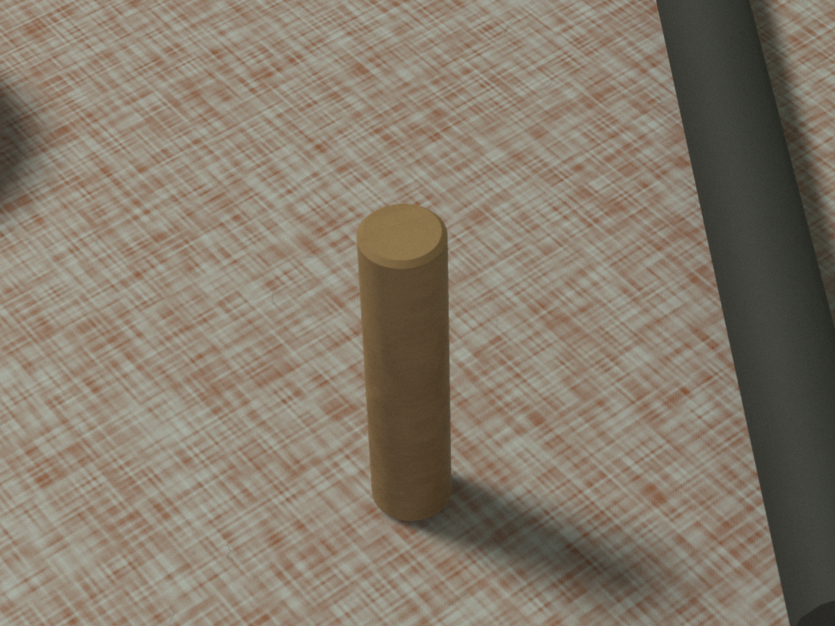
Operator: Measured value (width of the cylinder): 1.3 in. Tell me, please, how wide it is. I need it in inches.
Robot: 1.3 in.
